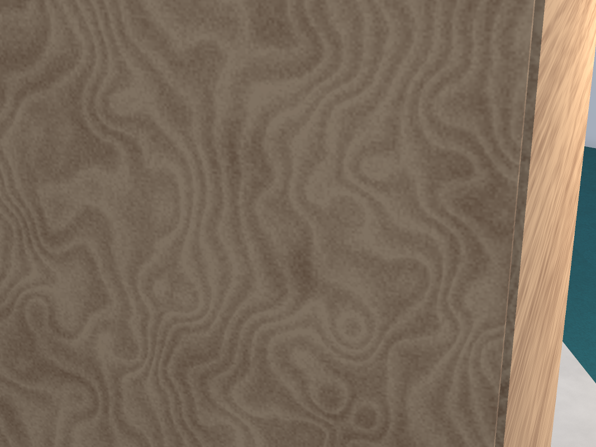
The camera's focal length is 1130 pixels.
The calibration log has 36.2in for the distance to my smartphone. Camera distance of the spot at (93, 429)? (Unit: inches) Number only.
21

